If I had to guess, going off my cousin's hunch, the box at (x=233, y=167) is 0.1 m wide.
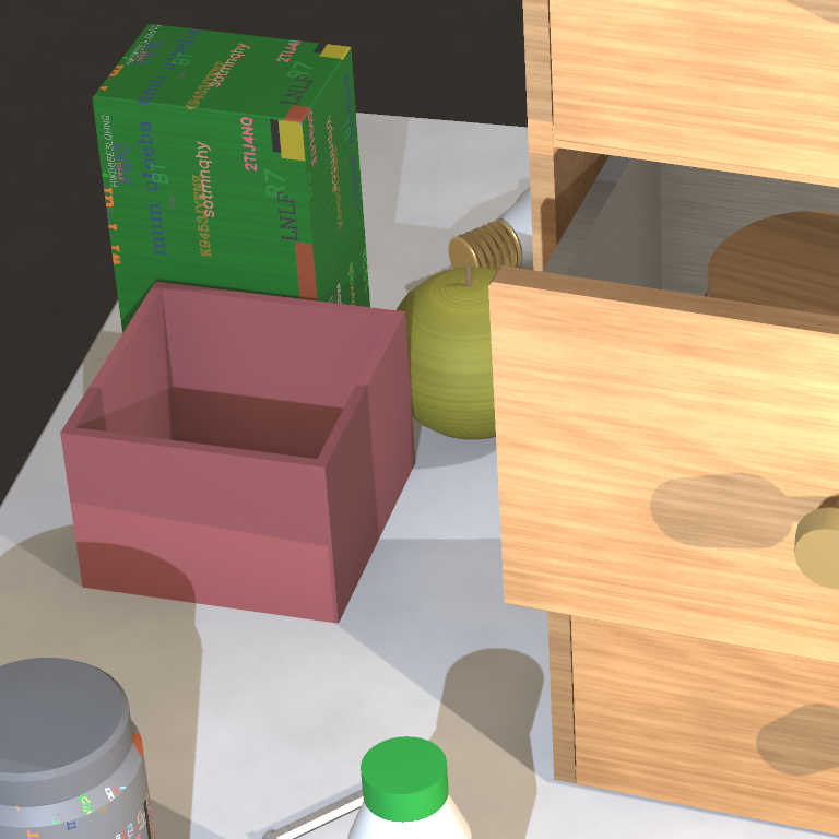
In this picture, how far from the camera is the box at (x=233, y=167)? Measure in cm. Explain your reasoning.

Real size: about 11.4 cm
Opposite edges: (103, 182), (358, 154)
Apparent size = sqrt((358 - 103)^2 + (182 - 154)^2) = 257 px
Focal length: about 3340 px
Depth = focal length * real size / apparent size = 3340 * 11.4 / 257 = 148.2 cm
